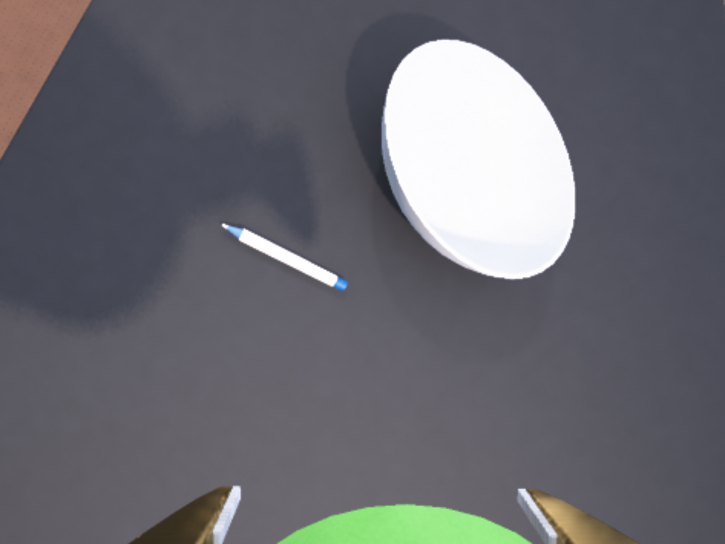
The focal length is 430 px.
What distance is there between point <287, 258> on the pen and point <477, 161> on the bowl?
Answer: 20.7 cm
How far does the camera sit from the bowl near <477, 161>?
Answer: 38.8 cm
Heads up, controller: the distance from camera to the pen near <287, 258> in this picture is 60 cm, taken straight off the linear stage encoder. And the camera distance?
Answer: 60 cm
